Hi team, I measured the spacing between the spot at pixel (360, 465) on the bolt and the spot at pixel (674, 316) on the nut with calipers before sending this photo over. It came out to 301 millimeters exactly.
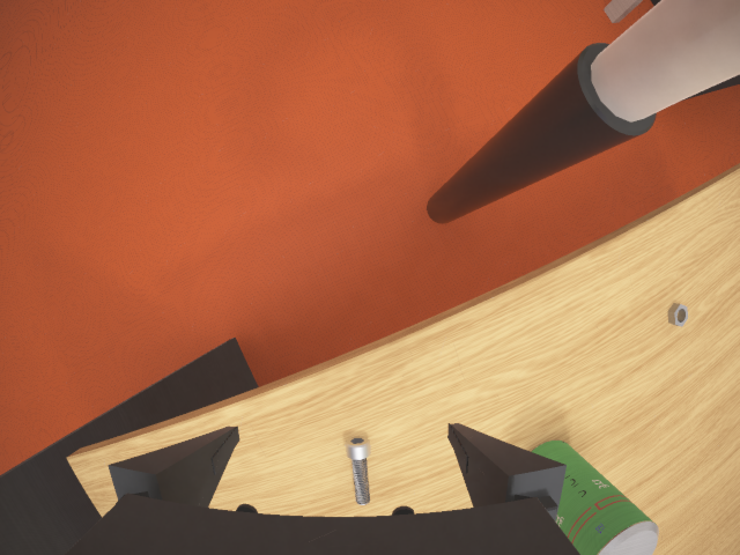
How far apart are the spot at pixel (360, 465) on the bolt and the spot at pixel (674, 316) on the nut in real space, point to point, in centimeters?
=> 30.1
